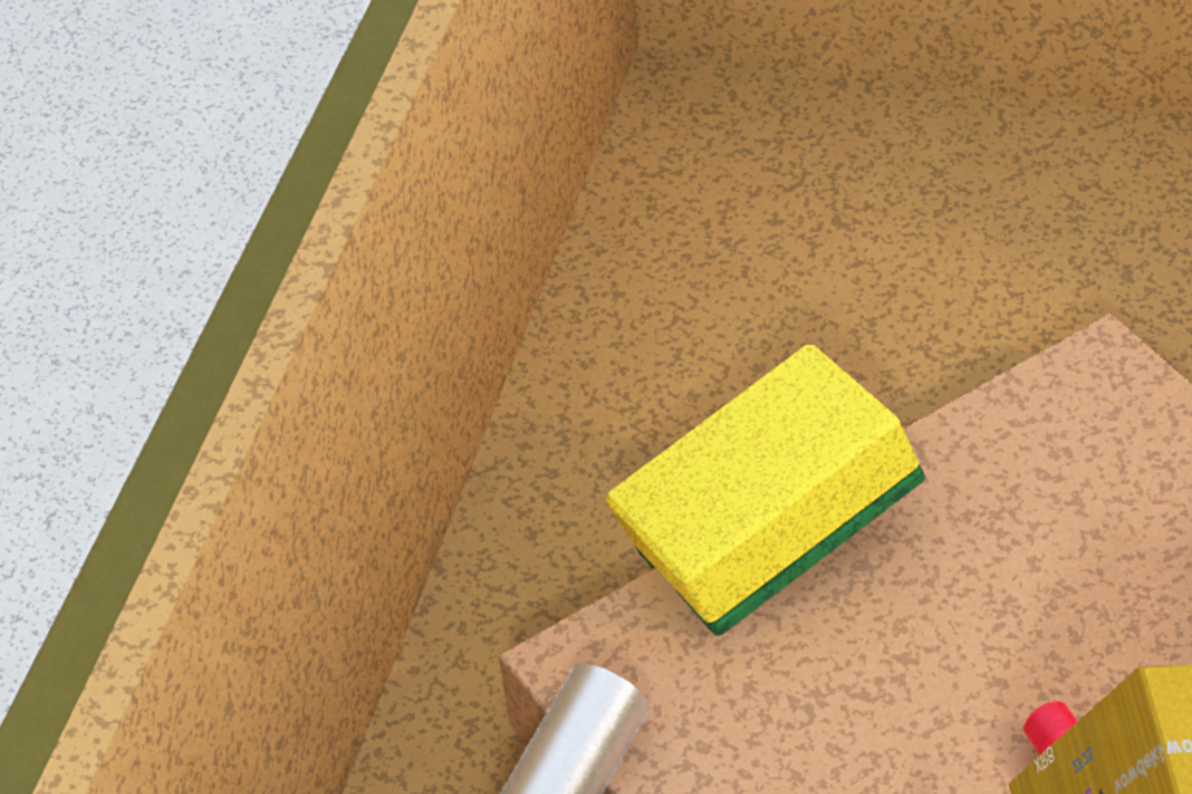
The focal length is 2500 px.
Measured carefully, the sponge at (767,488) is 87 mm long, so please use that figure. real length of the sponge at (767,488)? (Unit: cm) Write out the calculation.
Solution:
Physical size ≈ 8.7 cm (your figure)
Answer: 8.7 cm
